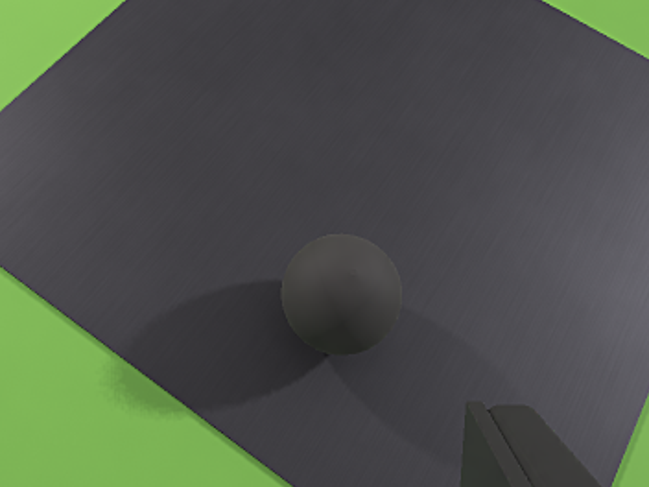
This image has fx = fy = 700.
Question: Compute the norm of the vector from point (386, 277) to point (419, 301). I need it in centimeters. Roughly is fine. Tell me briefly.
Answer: roughly 5 centimeters

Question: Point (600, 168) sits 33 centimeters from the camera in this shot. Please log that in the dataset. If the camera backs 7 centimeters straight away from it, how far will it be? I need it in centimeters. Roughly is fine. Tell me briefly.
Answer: That would be 40 centimeters.

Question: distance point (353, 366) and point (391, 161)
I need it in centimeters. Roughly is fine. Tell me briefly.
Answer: Straight line: 10 centimeters.

